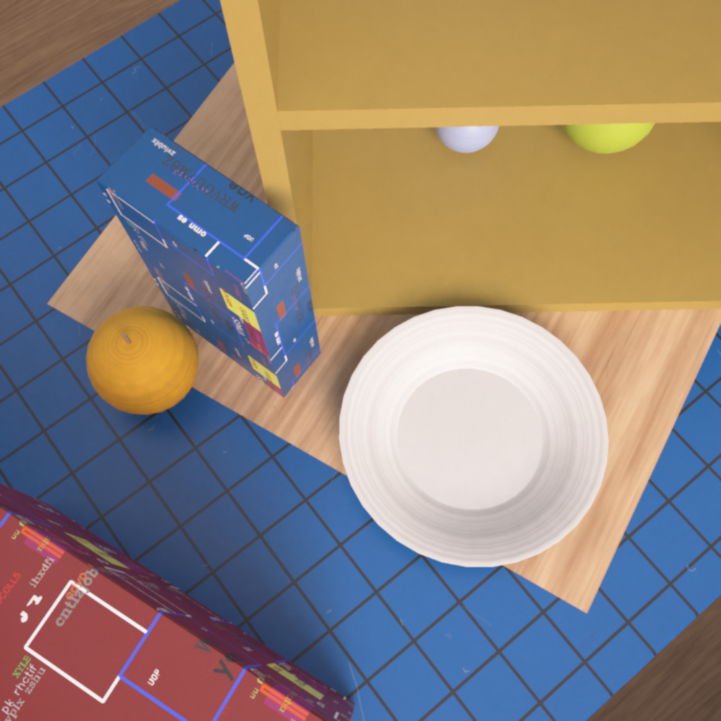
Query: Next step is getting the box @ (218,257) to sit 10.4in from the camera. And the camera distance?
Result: It's 13.2in away.
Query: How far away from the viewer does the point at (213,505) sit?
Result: Somewhere near 18.1in.
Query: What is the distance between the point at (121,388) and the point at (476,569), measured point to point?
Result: It's about 8.8in.
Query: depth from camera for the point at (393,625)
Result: The depth is 17.1in.
